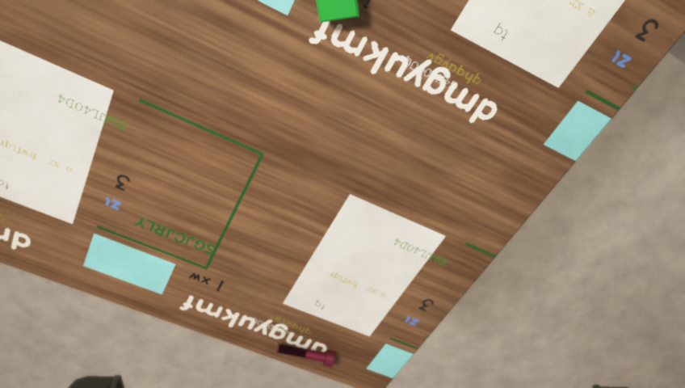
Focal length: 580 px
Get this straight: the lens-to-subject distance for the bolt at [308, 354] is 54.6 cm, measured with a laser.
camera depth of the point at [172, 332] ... 204.7 cm
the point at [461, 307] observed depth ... 195.3 cm
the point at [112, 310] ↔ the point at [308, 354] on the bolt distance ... 165.8 cm
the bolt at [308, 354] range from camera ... 54.6 cm
